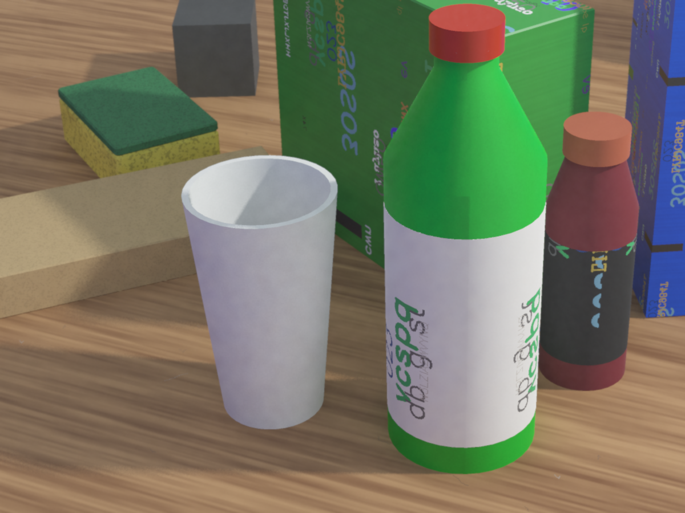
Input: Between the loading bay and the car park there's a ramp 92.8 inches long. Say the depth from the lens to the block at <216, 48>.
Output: roughly 38.3 inches
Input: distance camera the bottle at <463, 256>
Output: roughly 22.6 inches
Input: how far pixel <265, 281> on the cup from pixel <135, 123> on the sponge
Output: roughly 11.3 inches
